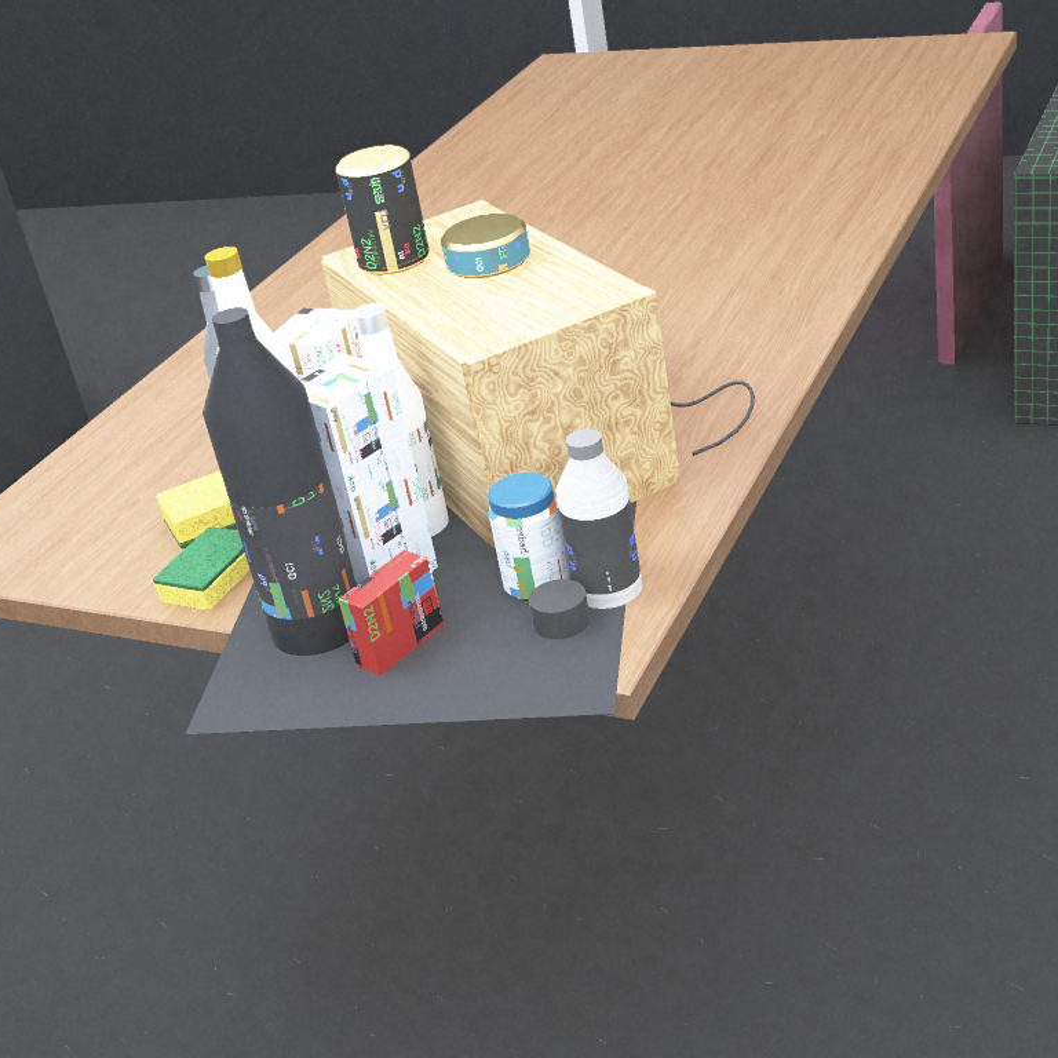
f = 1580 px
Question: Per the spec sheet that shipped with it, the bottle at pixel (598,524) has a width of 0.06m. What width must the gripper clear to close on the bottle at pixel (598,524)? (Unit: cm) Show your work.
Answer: Actual size = 6.0 cm (your figure)
Answer: 6.0 cm
